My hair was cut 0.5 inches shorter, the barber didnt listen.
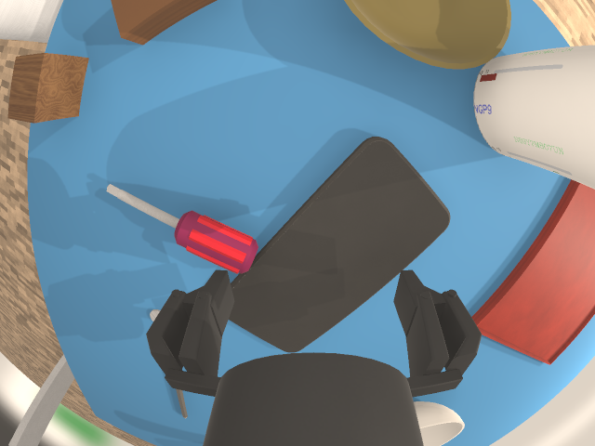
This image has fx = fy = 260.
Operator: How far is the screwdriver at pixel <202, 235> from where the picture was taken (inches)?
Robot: about 5.2 inches
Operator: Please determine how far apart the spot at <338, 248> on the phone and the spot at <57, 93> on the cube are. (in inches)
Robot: about 8 inches
